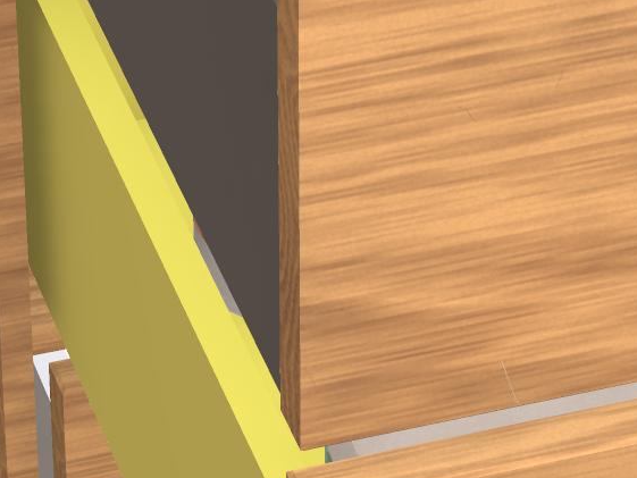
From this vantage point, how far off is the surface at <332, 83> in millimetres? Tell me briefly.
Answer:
It's 816 millimetres away.
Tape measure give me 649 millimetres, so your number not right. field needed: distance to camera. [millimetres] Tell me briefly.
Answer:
The camera is 649 millimetres from the surface at <332, 83>.
